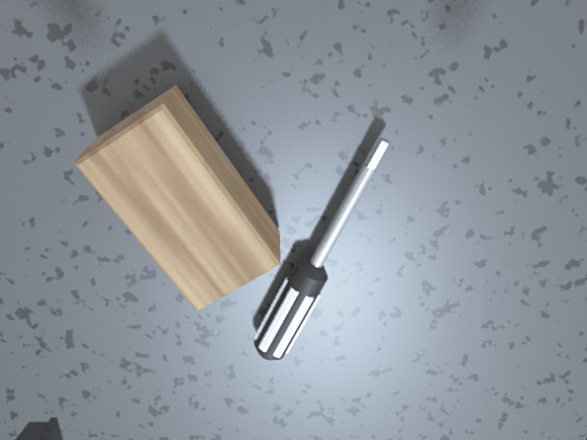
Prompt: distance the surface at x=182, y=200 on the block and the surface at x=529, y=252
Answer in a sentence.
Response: The distance from the surface at x=182, y=200 on the block to the surface at x=529, y=252 is 12.7 cm.

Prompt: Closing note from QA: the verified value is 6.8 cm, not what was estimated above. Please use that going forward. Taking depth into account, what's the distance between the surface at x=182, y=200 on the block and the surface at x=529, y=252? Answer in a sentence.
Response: Taking depth into account, the surface at x=182, y=200 on the block and the surface at x=529, y=252 are 6.8 cm apart.

